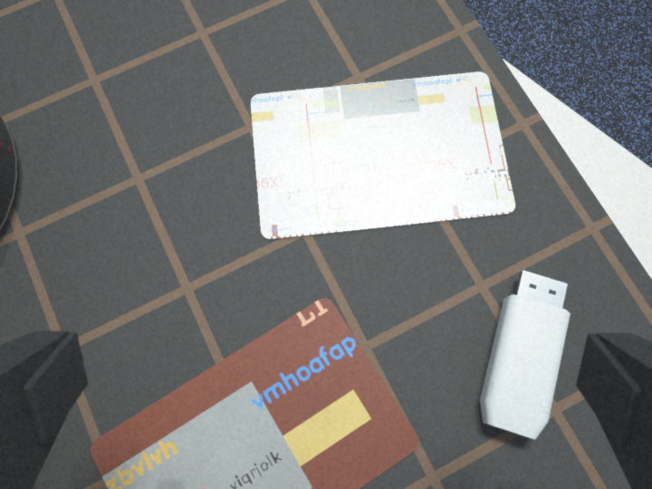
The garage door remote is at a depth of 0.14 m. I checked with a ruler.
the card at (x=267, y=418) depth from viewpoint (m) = 0.158
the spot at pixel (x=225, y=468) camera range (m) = 0.155
